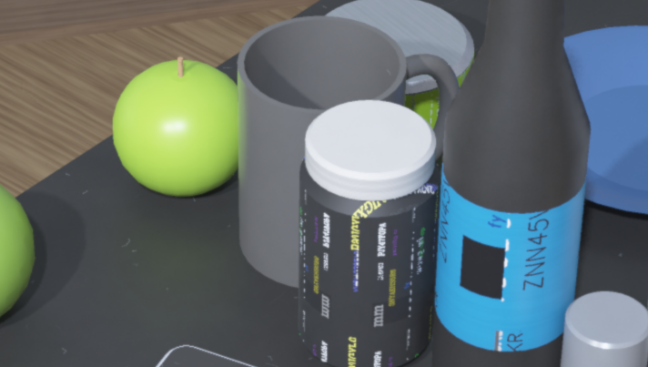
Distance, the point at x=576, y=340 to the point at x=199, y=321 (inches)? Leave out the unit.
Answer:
7.3
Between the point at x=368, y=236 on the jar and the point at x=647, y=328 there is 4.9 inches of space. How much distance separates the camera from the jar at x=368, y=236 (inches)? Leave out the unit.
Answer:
39.9
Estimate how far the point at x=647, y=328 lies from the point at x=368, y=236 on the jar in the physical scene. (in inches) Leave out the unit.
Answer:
4.9
